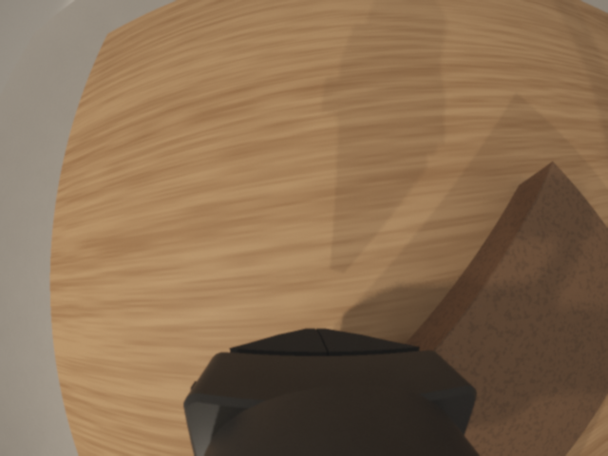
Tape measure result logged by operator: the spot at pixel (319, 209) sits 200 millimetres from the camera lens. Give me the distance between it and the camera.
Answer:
200 millimetres.
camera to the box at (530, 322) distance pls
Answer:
119 millimetres.
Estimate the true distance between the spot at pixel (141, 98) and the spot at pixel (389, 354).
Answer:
324 millimetres.
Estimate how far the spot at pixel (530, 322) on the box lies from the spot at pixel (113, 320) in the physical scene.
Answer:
308 millimetres.
